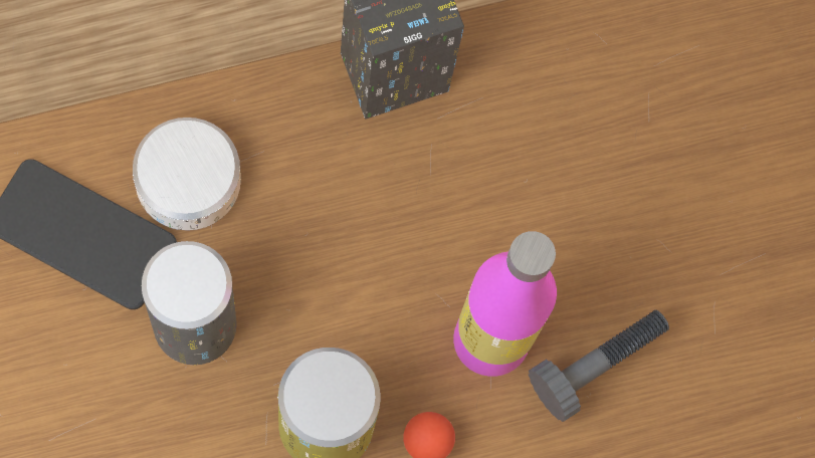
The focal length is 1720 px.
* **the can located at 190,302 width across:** 2.5 in
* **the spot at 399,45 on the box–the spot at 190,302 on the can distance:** 9.7 in
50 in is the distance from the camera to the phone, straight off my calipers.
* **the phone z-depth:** 50 in
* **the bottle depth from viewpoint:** 43.4 in
